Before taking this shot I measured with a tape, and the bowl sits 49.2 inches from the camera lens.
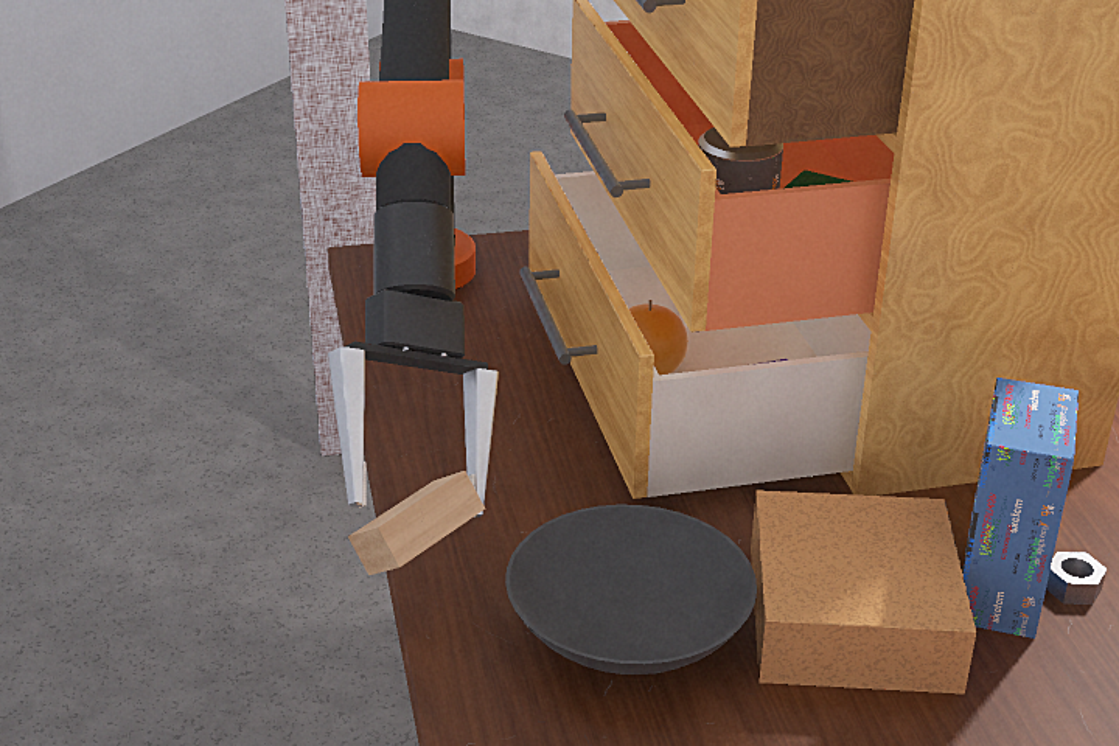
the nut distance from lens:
48.6 inches.
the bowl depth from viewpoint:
49.2 inches.
